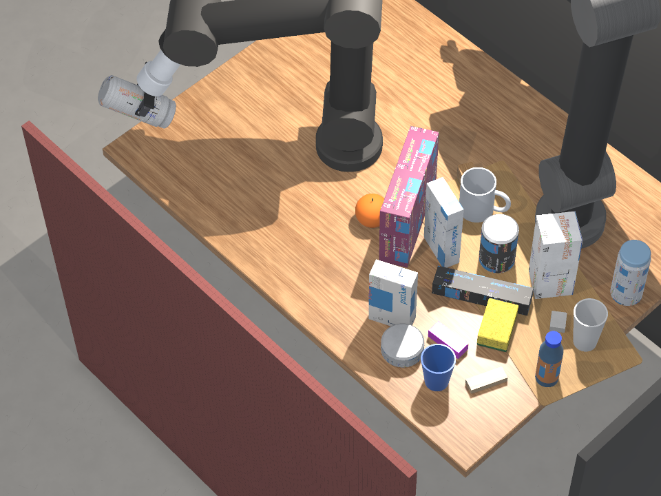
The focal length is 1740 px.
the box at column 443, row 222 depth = 3.43 metres
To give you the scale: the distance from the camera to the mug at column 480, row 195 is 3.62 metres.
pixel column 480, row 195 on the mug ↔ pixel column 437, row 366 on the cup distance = 0.39 metres
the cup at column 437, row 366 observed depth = 3.47 metres
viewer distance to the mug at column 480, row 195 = 3.62 metres
